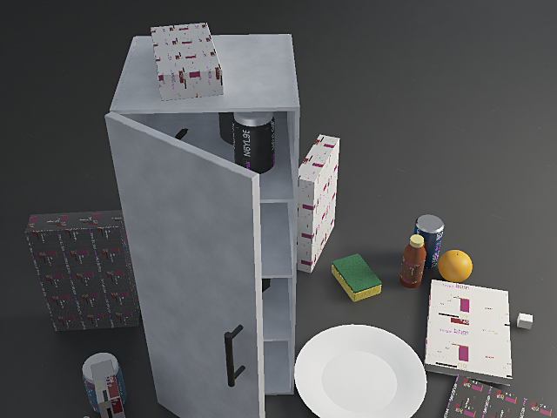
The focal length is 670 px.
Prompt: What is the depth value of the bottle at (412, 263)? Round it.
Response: 1.51 m

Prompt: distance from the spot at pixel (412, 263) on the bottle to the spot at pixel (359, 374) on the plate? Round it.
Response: 0.3 m

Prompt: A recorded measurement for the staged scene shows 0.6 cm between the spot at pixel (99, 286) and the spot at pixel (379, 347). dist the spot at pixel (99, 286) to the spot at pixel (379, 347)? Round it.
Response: 0.6 cm can't be right. It looks like about 0.6 m.

